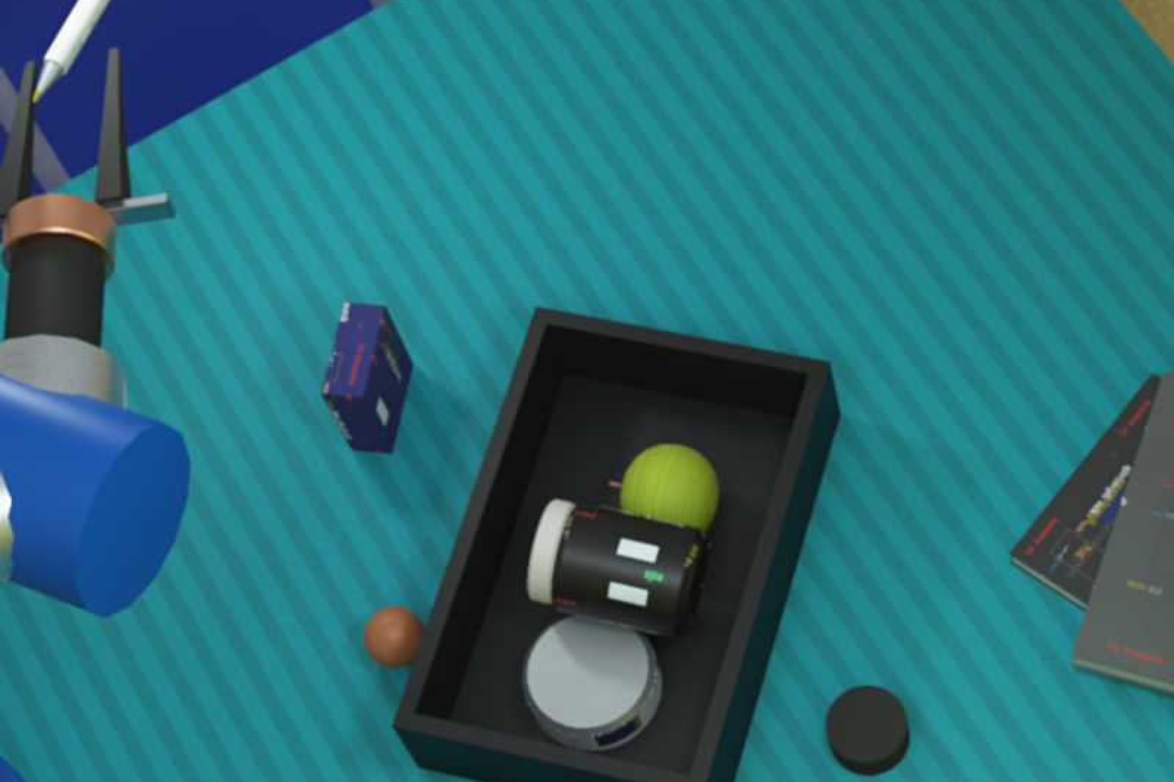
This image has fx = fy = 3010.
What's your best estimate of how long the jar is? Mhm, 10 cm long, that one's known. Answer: 10 cm
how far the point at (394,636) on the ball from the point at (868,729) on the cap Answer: 29 cm
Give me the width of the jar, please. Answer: 6 cm
